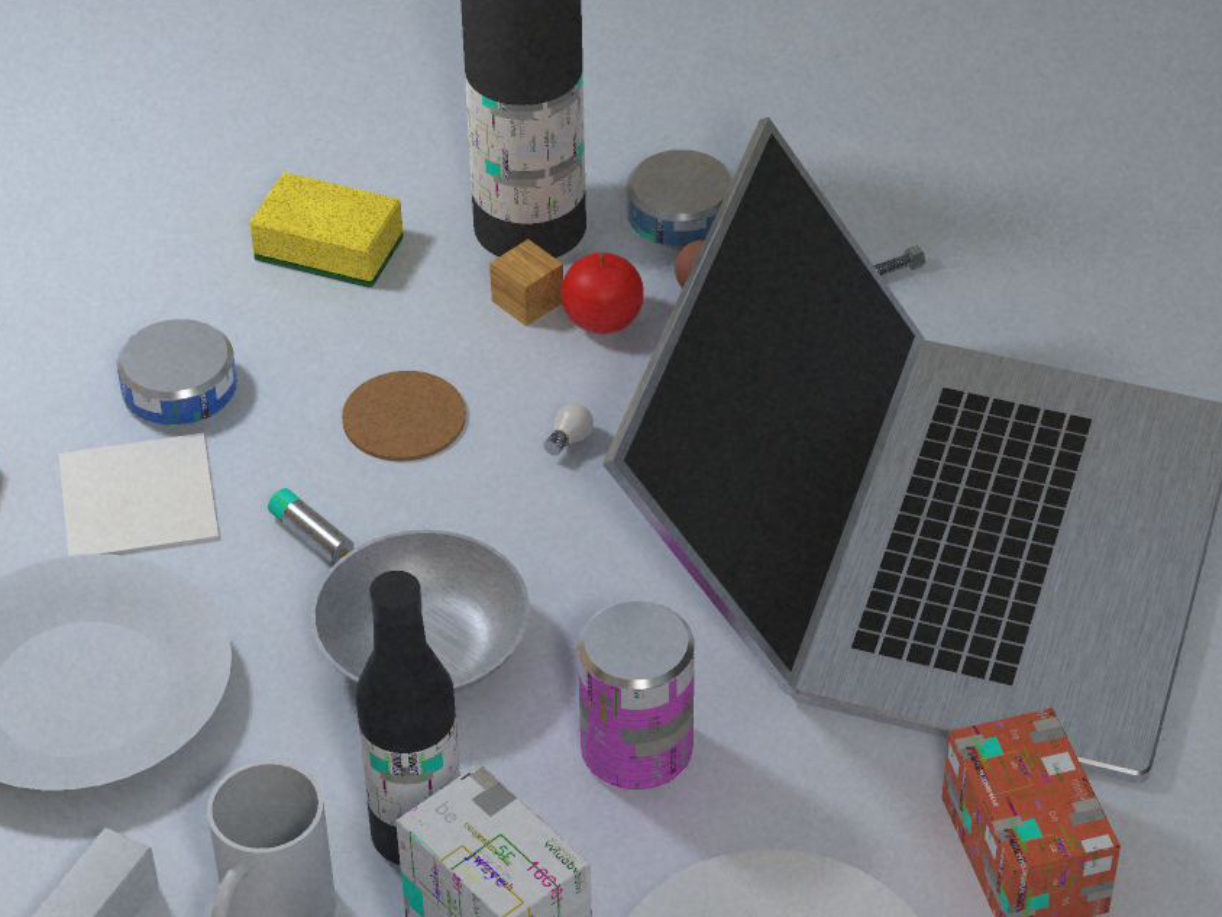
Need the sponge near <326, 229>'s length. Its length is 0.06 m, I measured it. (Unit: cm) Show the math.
Real size ≈ 6.0 cm (your figure)
So the length is 6.0 cm.
